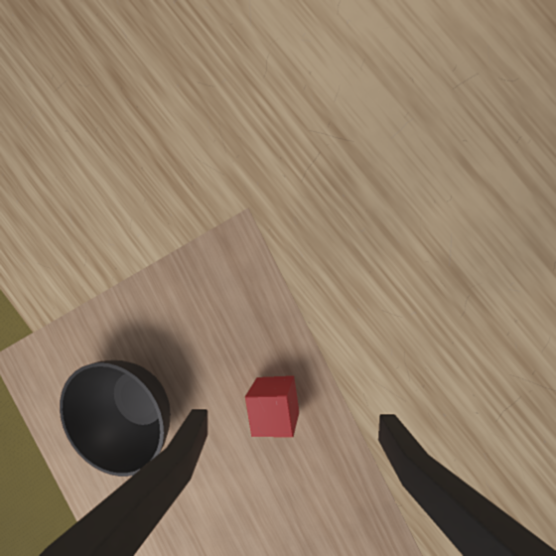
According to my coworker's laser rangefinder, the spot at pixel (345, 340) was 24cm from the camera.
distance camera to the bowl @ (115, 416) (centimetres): 29
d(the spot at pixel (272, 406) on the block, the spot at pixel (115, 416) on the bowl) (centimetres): 18
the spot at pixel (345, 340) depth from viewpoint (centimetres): 24
